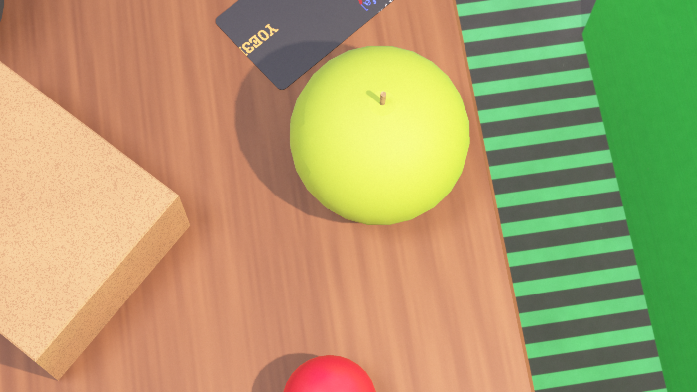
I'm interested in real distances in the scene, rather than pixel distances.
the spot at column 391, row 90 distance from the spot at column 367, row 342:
12.4 cm
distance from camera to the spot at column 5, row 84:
56.9 cm
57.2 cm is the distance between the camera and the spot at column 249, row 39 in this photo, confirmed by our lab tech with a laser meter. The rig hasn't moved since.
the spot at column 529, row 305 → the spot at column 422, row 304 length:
71.7 cm
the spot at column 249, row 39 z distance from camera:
57.2 cm
